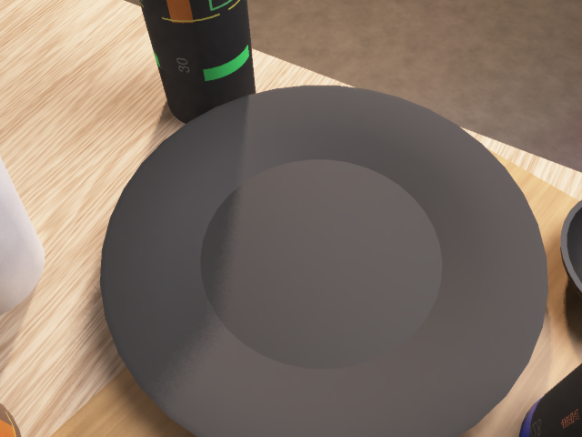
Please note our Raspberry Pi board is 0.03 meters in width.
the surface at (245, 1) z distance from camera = 0.32 meters
